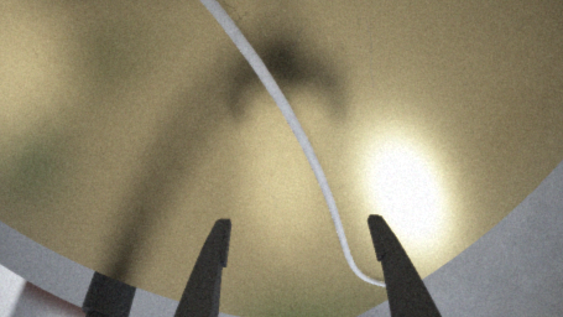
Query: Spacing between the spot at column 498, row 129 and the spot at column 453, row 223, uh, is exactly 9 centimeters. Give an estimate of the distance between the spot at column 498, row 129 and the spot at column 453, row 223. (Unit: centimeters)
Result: 9 centimeters
